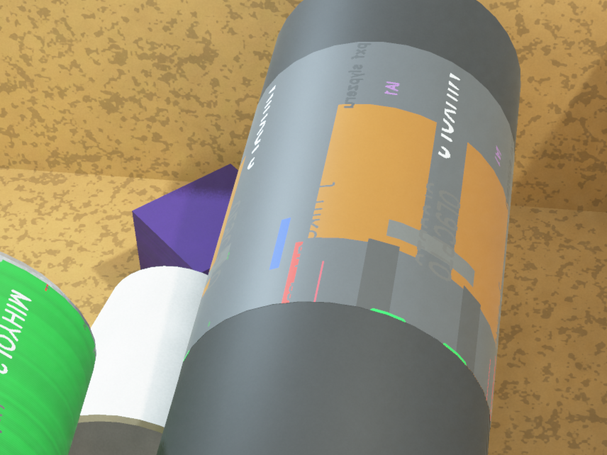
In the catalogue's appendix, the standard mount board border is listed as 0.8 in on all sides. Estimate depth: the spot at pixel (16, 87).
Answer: 24.1 in
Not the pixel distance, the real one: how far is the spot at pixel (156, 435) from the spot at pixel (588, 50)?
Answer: 8.3 in
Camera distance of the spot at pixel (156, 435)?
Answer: 20.2 in
